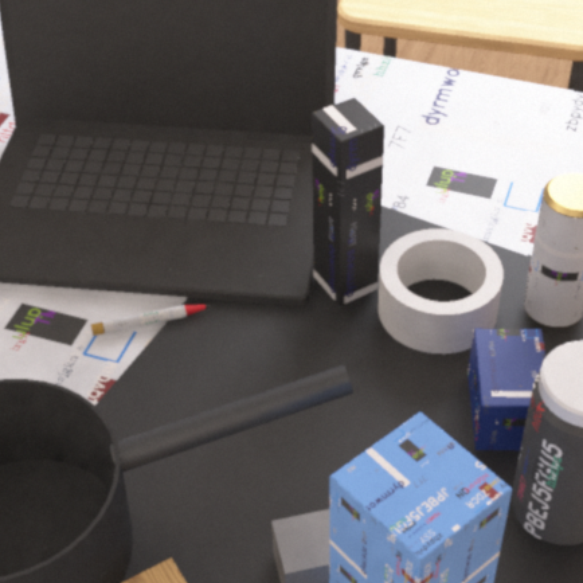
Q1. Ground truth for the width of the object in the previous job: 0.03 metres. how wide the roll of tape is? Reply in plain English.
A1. Edge to edge, the roll of tape spans 0.1 metres.

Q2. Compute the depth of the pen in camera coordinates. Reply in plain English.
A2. The pen has a depth from the camera of 1.009 metres.

